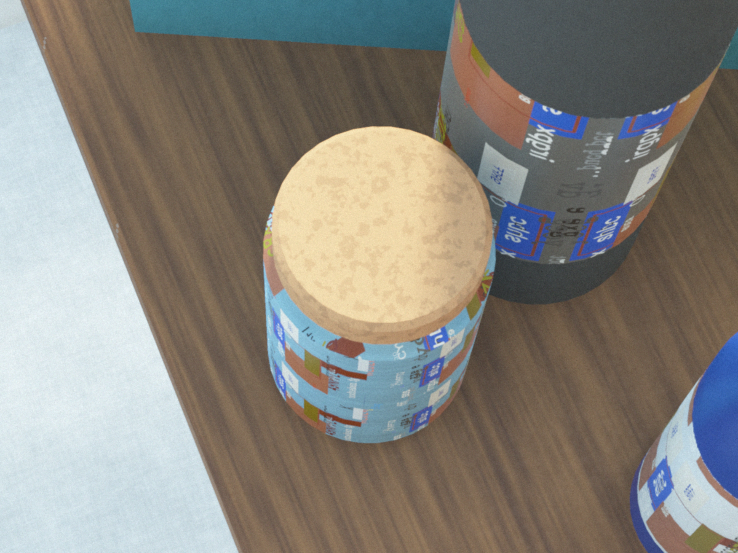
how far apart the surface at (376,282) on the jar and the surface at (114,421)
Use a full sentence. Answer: Going straight from the surface at (376,282) on the jar to the surface at (114,421) covers 106.9 cm.
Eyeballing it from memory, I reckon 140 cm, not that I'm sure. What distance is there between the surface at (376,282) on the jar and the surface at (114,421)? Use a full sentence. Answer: Between the surface at (376,282) on the jar and the surface at (114,421), the distance is 106.9 cm.
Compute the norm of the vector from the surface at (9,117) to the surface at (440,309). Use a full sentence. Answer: As the crow flies, the surface at (9,117) to the surface at (440,309) is 119.4 cm.
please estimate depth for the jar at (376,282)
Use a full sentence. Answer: The z-distance from the camera to the jar at (376,282) is 50.1 cm.
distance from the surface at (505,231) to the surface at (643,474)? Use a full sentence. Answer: The 3D distance between the surface at (505,231) and the surface at (643,474) comes to 8.9 cm.
